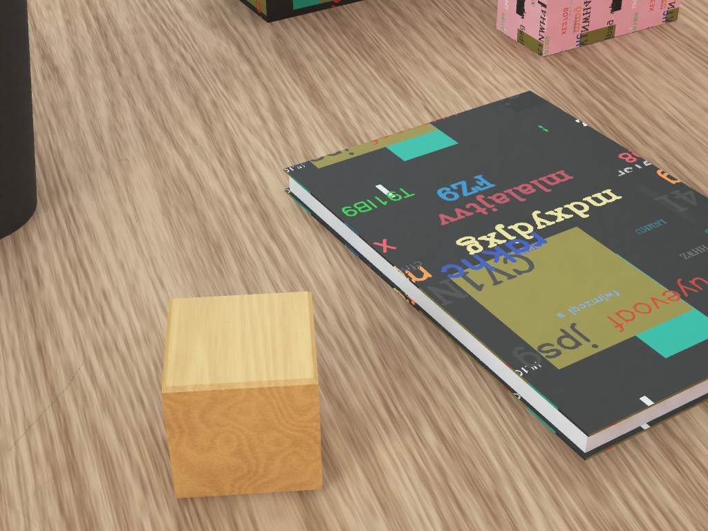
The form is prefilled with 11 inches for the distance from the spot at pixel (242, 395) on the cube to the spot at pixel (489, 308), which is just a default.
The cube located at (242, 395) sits 13.7 inches from the camera.
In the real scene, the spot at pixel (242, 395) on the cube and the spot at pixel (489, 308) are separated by 4.5 inches, point to point.
